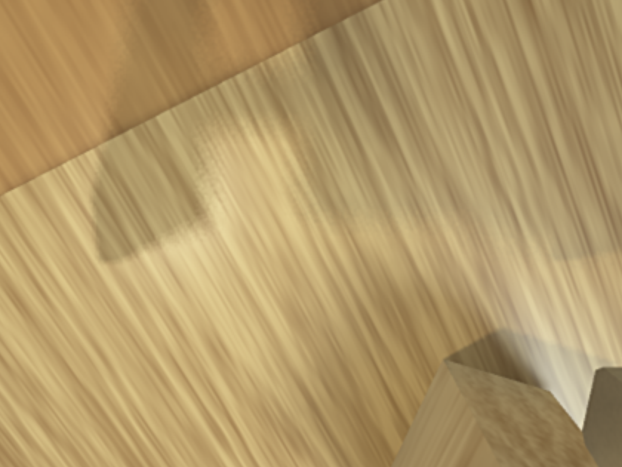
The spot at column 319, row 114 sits 11.4 cm from the camera.
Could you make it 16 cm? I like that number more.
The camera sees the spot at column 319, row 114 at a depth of 11.4 cm.
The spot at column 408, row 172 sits 12 cm from the camera.
